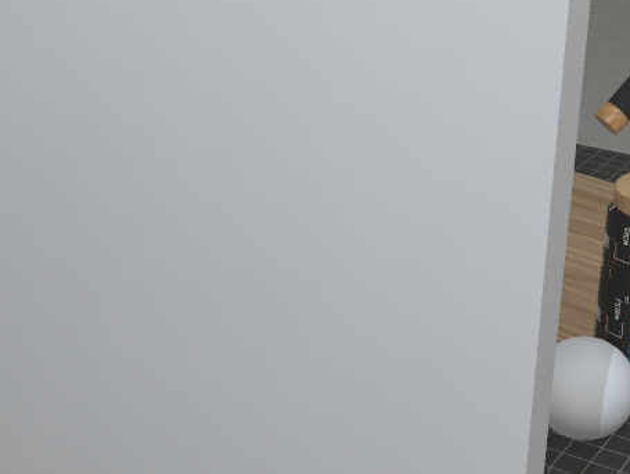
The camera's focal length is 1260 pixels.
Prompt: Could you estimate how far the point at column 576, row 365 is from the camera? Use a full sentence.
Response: Seen from the camera, the point at column 576, row 365 lies at a depth of 78.2 centimeters.

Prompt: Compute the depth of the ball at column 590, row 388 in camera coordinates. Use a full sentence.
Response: The ball at column 590, row 388 has a depth from the camera of 77.5 centimeters.

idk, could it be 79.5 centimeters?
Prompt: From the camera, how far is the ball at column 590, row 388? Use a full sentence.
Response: Along the camera's viewing axis, the ball at column 590, row 388 is 77.5 centimeters out.

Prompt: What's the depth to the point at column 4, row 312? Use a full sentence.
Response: Measured from the camera, the point at column 4, row 312 is 65 centimeters away.

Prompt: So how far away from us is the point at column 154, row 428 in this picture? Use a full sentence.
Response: The distance between the lens and the point at column 154, row 428 is 61.7 centimeters.

